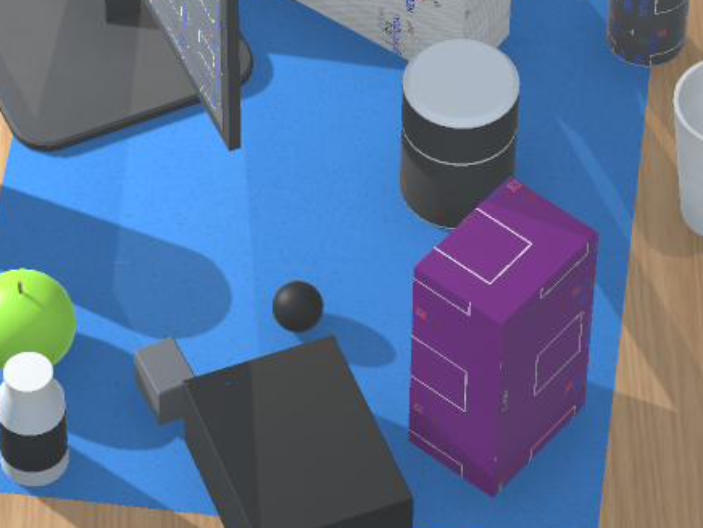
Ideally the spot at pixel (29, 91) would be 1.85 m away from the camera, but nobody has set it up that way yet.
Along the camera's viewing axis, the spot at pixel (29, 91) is 2.99 m out.
